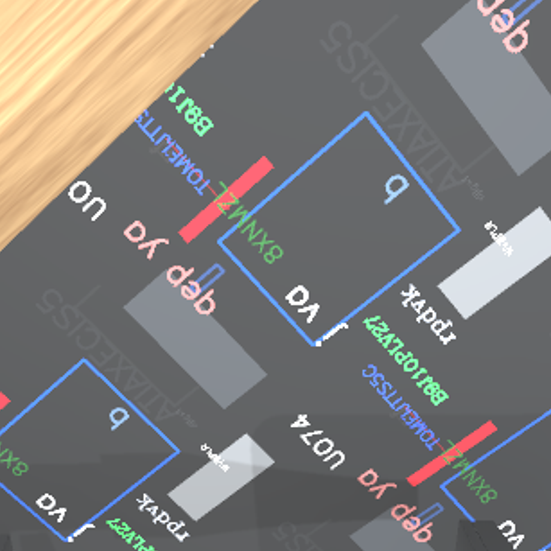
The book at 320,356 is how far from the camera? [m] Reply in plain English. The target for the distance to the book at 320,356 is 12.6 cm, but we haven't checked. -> Roughly 0.133 meters from the viewpoint.
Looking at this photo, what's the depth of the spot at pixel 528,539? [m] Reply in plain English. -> It's 0.149 meters away.
